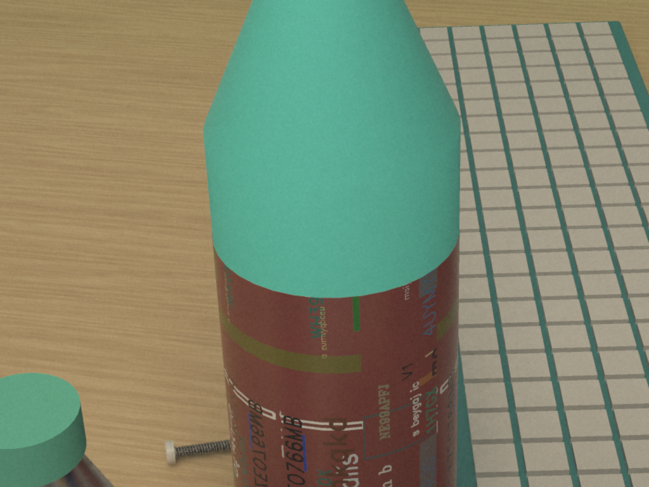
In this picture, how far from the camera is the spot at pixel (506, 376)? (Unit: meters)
Approximately 0.624 m.

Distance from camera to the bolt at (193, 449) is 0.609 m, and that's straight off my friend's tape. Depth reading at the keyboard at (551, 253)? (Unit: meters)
Approximately 0.694 m.

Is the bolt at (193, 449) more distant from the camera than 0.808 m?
No.

